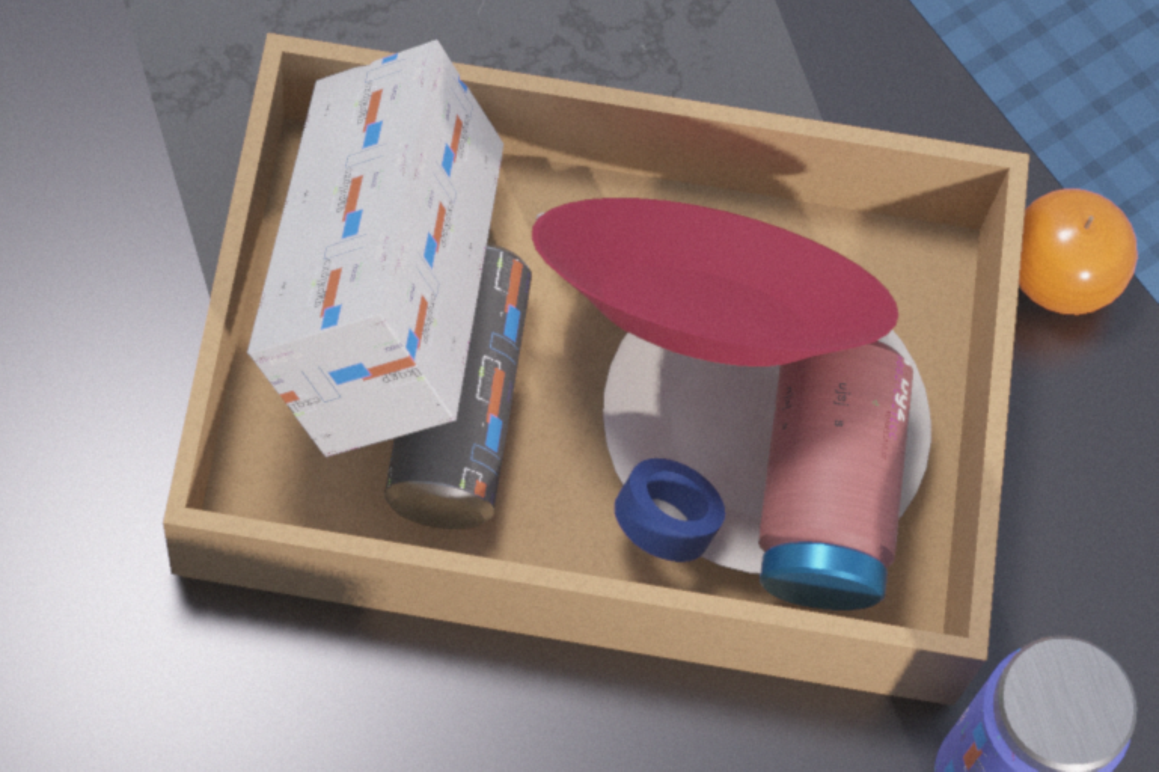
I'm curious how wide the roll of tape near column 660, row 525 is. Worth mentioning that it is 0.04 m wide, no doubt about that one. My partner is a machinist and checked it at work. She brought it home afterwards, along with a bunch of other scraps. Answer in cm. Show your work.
Actual span ≈ 4.0 cm (from the question)
There's nothing to calculate: the width is 4.0 cm.
